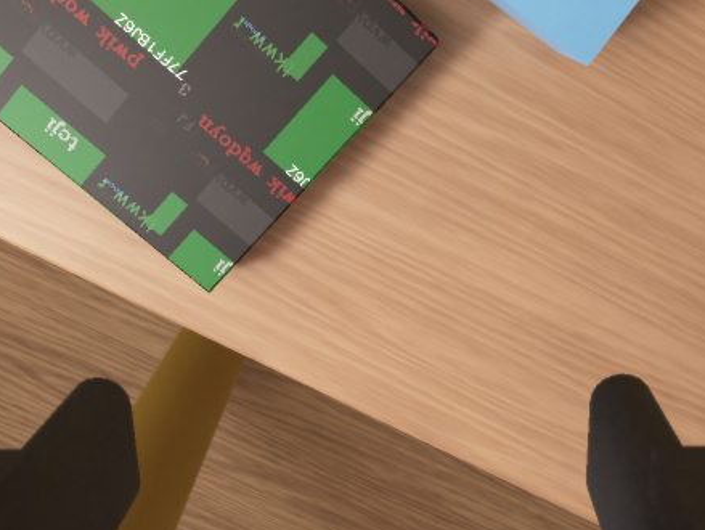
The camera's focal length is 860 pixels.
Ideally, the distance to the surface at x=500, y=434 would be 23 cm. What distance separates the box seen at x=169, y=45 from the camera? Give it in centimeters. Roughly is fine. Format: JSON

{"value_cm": 25}

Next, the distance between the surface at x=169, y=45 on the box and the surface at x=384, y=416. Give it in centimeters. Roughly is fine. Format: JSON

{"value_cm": 15}

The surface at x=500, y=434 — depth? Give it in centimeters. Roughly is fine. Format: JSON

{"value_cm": 31}

